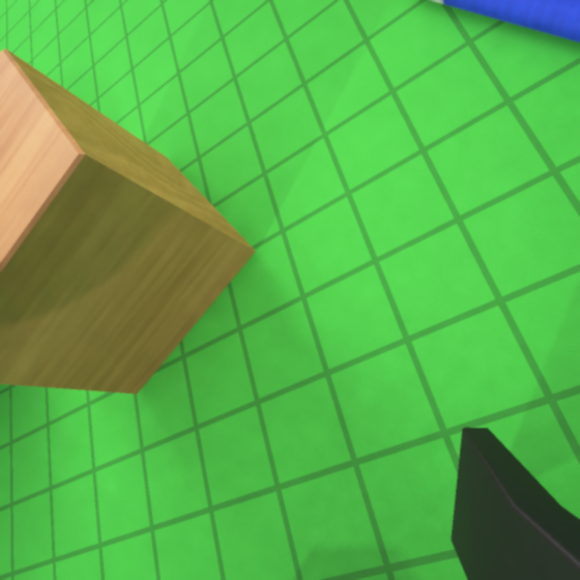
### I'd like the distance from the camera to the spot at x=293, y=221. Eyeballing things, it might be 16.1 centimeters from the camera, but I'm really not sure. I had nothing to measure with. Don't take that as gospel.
It's roughly 12.6 centimeters from the lens.

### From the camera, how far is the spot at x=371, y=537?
Roughly 9.5 centimeters from the viewpoint.

